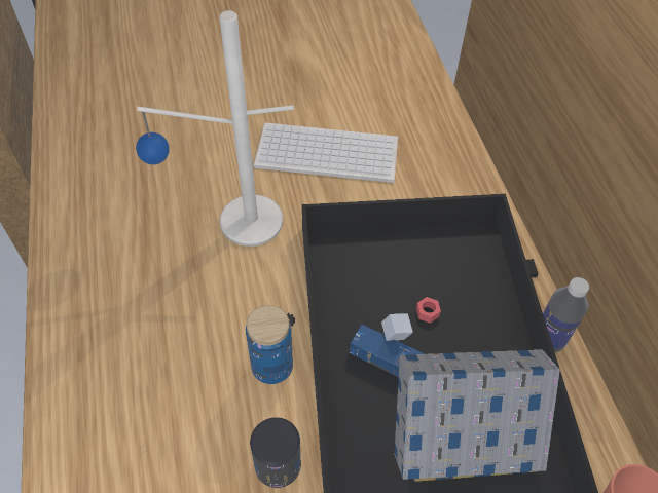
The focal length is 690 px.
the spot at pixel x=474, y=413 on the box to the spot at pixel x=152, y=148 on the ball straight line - 681 millimeters
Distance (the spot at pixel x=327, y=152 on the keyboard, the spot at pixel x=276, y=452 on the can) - 704 millimeters
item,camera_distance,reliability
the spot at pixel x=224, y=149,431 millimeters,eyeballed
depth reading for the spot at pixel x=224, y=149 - 1513 millimeters
